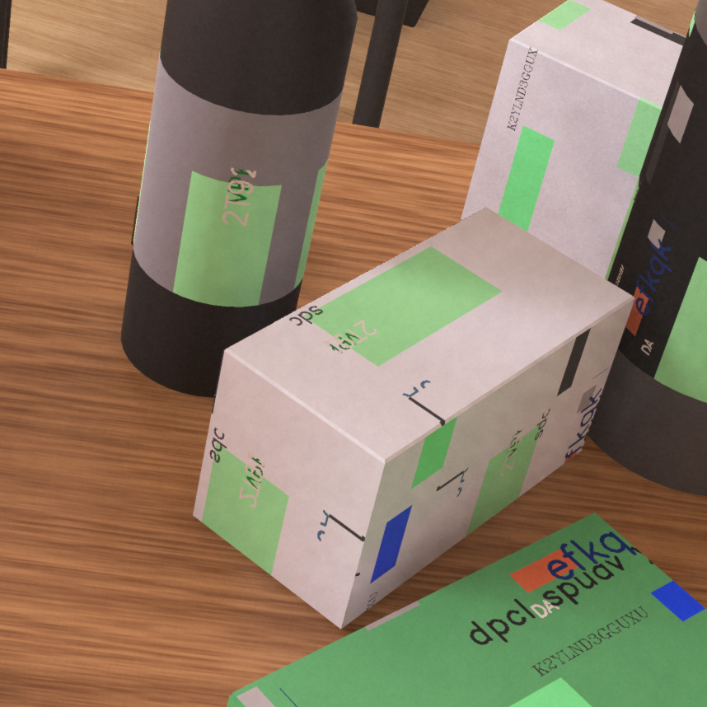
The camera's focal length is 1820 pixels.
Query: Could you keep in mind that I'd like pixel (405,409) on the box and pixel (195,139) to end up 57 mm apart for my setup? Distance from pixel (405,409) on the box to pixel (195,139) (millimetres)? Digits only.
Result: 113
